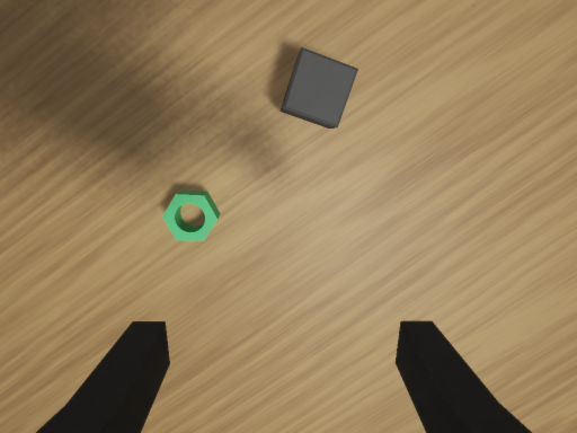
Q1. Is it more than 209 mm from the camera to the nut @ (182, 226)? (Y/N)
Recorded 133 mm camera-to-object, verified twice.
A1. N

